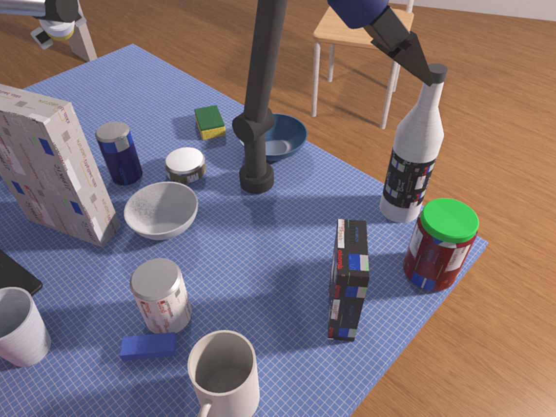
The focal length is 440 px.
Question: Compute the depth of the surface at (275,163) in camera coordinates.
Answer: 0.972 m

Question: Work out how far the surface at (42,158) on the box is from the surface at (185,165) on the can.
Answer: 0.293 m

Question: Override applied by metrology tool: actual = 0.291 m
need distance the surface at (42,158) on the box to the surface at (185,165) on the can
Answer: 0.291 m

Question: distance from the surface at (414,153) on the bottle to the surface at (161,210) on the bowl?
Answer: 0.481 m

